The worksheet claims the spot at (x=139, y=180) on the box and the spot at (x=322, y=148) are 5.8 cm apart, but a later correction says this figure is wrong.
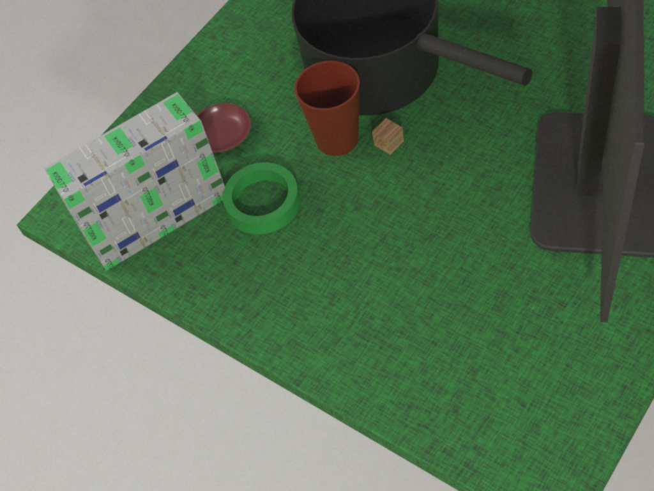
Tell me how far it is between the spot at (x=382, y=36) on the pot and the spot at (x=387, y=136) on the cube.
21.3 cm
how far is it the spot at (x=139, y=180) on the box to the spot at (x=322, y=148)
26.5 cm
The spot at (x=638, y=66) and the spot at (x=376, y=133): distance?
51.2 cm
